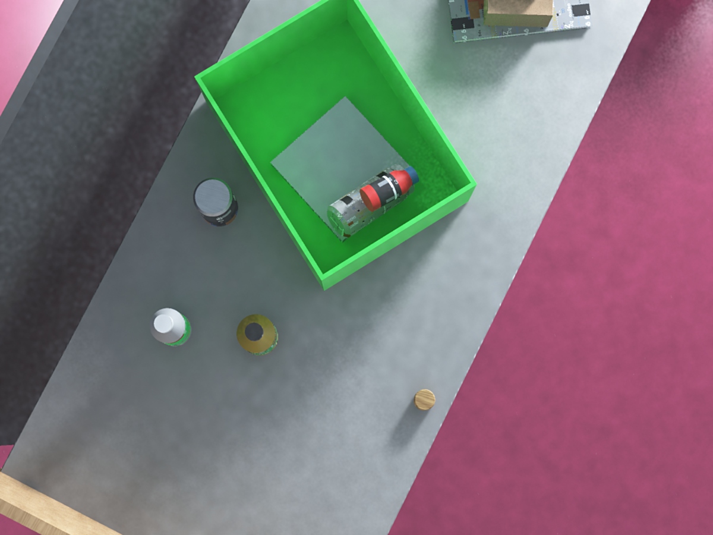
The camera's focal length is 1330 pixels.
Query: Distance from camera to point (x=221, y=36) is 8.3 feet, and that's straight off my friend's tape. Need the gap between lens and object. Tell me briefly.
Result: Point (x=221, y=36) sits 8.3 feet from the camera.
